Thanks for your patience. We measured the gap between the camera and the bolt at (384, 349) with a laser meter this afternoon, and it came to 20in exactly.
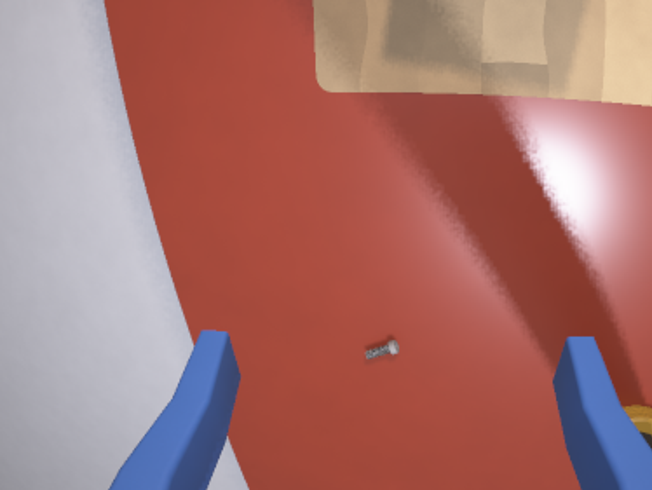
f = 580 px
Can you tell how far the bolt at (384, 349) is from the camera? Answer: It's 20in away.
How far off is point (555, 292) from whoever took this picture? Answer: It's 18.1in away.
